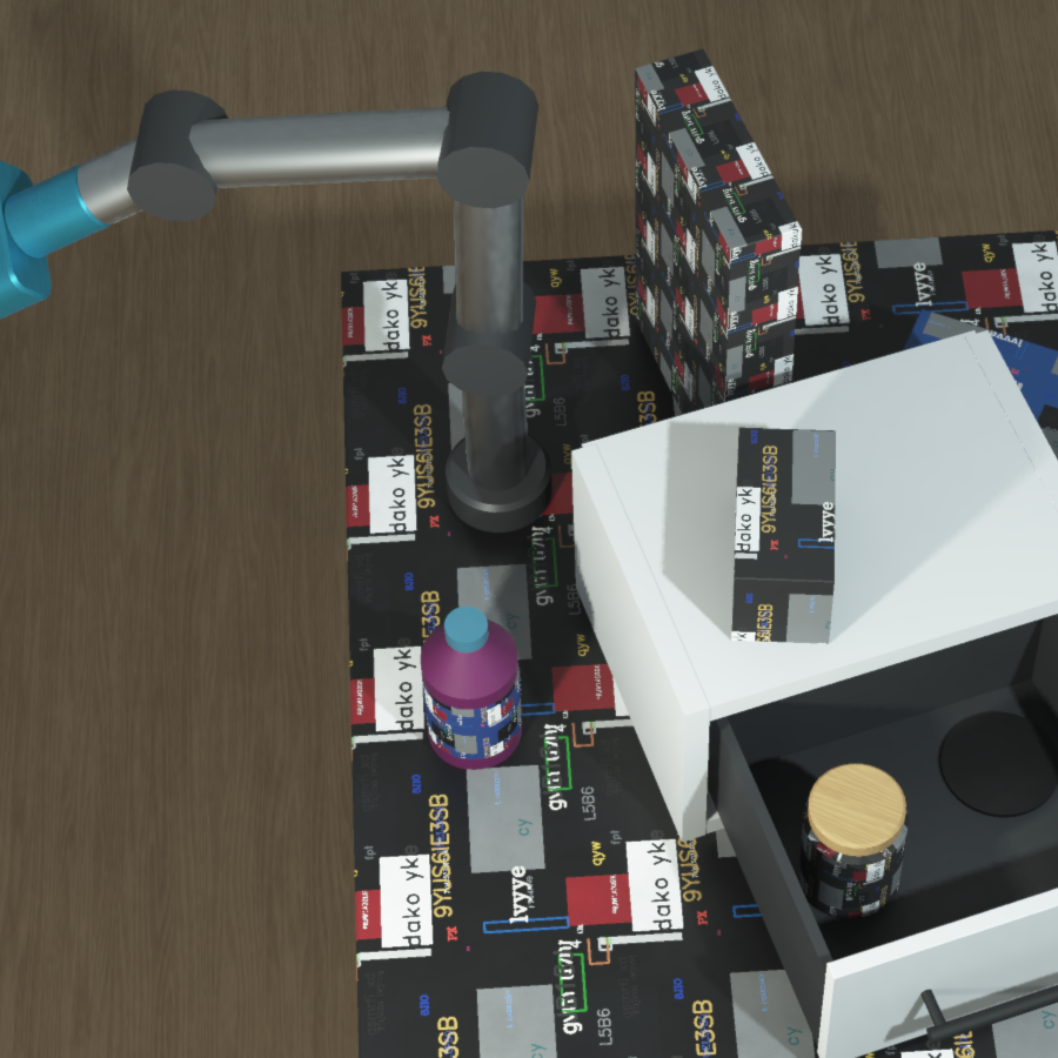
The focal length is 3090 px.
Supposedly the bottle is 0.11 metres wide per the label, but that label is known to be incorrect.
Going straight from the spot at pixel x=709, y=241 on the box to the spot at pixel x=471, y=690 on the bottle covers 0.36 metres.
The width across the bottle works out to 0.07 metres.
